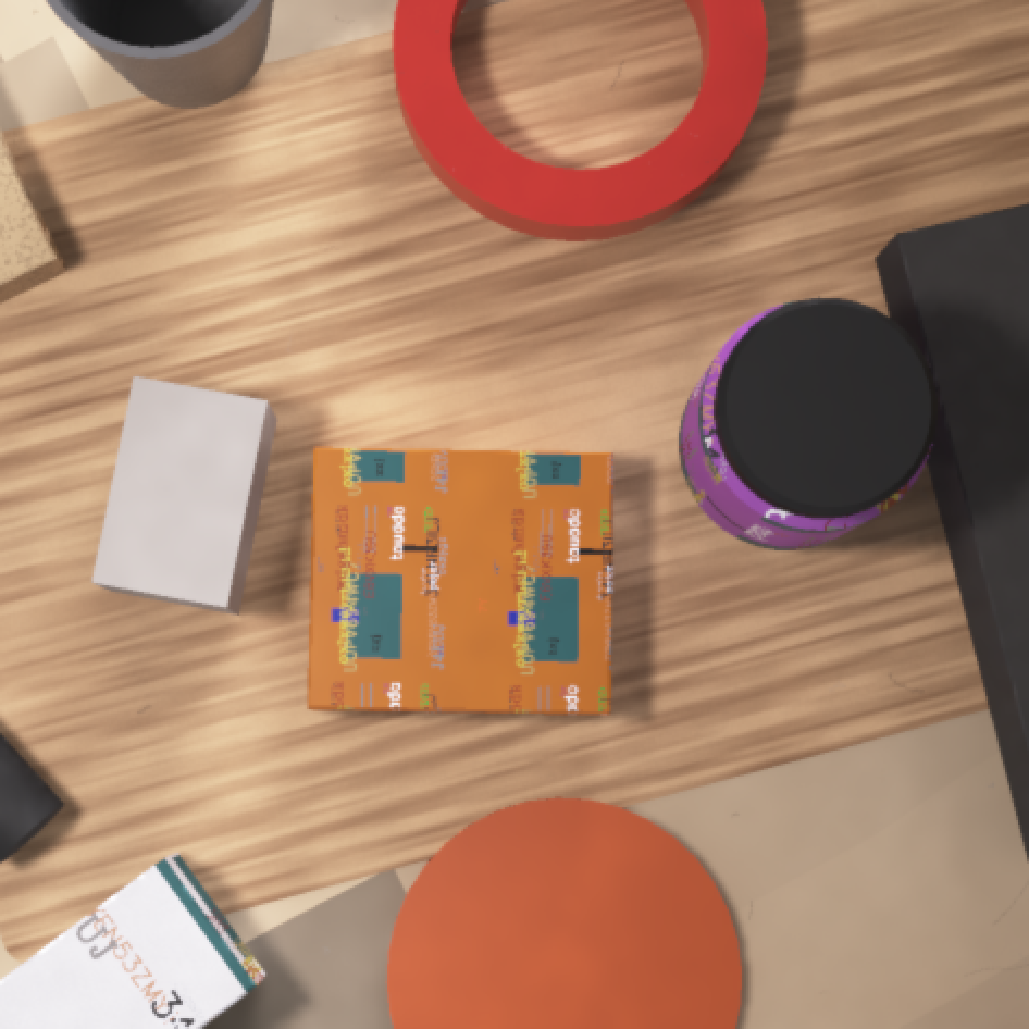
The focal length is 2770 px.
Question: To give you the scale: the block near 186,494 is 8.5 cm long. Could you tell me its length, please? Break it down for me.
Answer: Actual size ≈ 8.5 cm (your figure)
No estimate is needed, so the answer is 8.5 cm.
